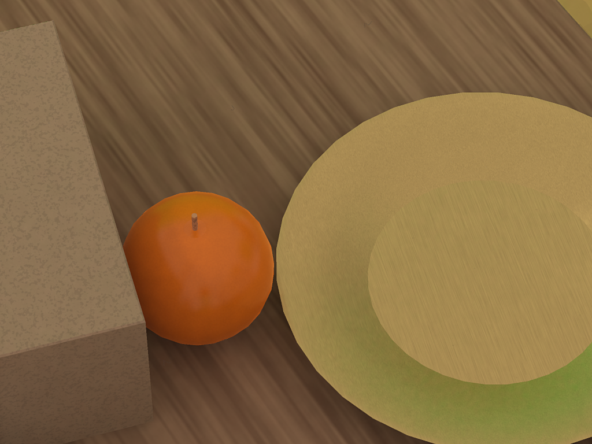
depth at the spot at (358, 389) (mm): 1072
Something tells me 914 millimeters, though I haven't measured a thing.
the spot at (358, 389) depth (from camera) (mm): 1072
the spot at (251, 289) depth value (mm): 1066
